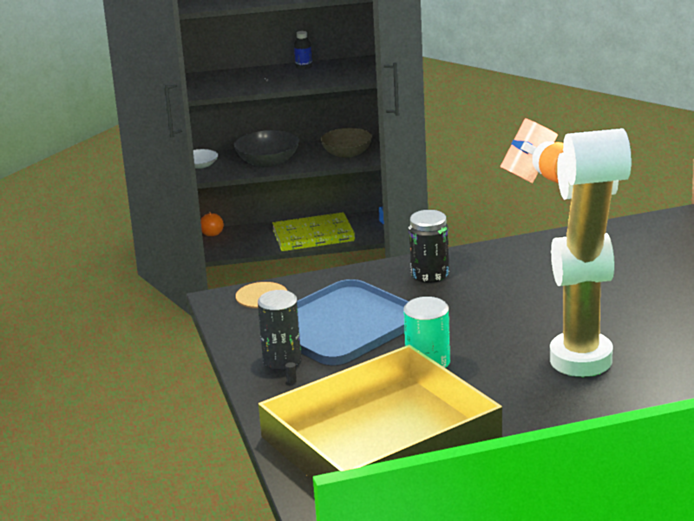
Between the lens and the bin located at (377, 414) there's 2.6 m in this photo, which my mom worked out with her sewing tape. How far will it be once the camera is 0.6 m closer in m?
Going by the figure you gave, it's 2 m.
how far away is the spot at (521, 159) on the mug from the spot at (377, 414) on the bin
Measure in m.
It comes to 0.62 m.
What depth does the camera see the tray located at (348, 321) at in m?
It's 2.88 m away.
